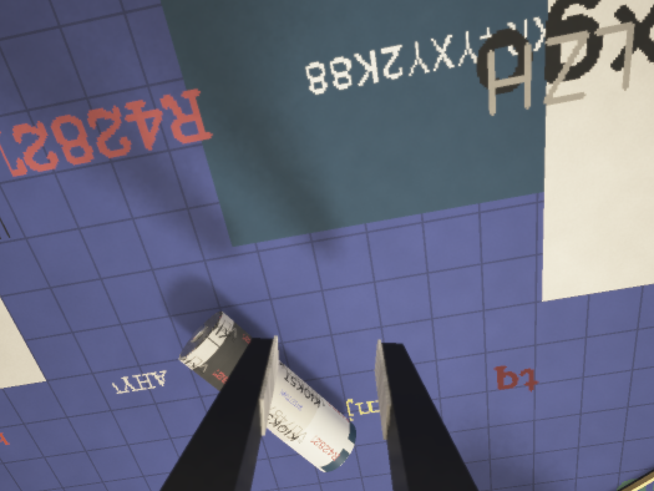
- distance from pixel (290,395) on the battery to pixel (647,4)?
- 15.8 cm
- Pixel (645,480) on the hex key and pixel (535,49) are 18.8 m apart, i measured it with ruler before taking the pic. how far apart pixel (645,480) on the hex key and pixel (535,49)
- 18.8 m can't be right. It looks like about 18.8 cm.
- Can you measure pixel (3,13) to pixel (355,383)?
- 16.2 cm
